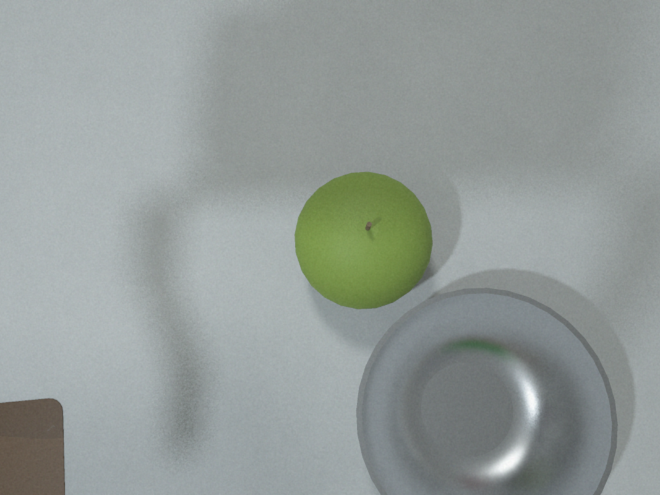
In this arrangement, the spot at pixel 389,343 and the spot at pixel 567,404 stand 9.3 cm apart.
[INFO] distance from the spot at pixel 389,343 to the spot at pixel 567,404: 9.3 cm
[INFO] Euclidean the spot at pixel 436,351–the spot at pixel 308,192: 10.8 cm
